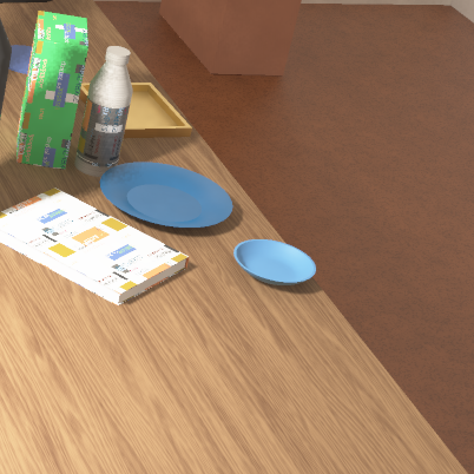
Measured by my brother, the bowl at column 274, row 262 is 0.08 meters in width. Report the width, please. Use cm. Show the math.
Real size ~ 8.0 cm, as given
There's nothing to calculate: the width is 8.0 cm.
